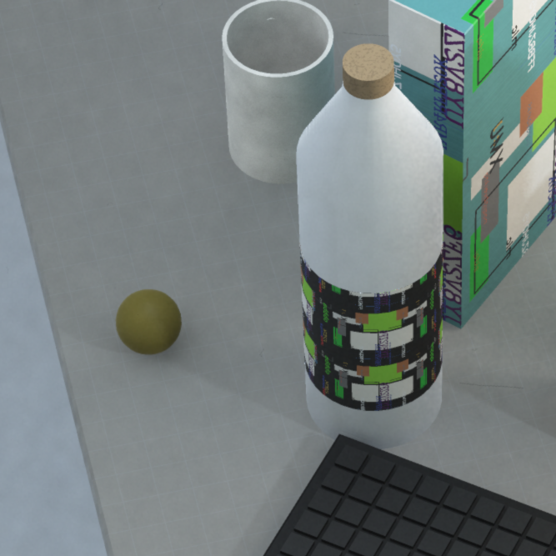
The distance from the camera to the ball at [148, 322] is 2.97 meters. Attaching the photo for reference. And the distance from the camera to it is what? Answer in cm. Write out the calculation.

Distance from the camera = 297.0 cm (your figure)
There's nothing to calculate: the depth is 297.0 cm.
